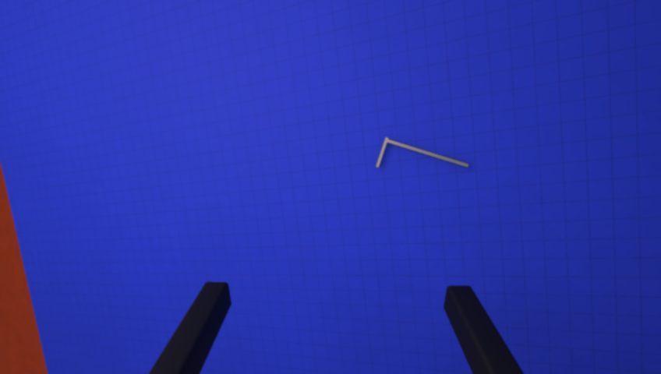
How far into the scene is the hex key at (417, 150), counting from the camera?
7.2 inches
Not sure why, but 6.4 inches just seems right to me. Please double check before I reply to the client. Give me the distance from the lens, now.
7.2 inches
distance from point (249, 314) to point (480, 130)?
8.2 inches
